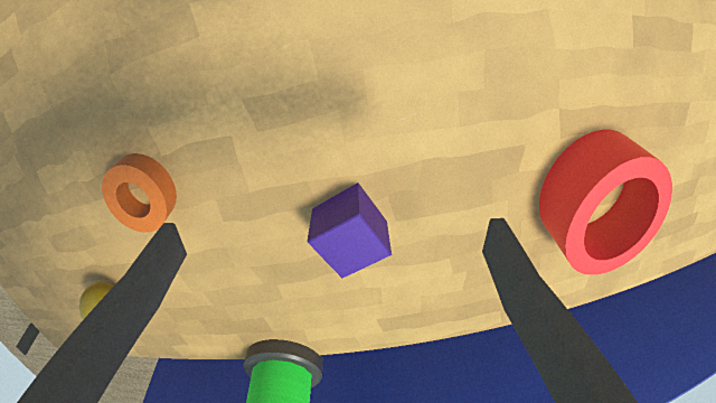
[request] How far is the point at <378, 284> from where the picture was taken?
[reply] Approximately 29.6 cm.
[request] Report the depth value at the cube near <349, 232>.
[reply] Close to 21.4 cm.
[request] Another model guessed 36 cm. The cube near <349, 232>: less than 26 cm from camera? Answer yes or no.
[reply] Yes.
